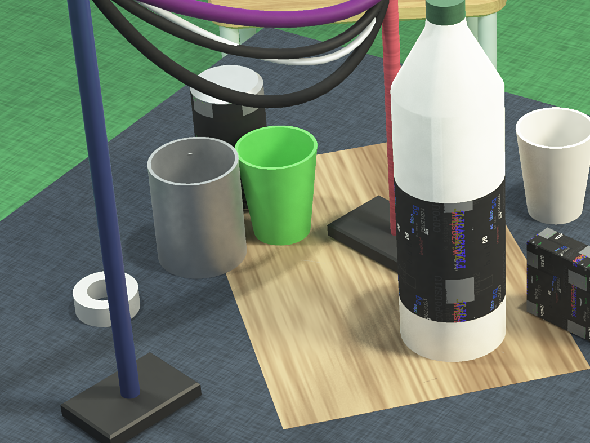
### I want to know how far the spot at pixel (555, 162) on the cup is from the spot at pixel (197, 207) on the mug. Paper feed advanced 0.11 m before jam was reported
about 0.31 m

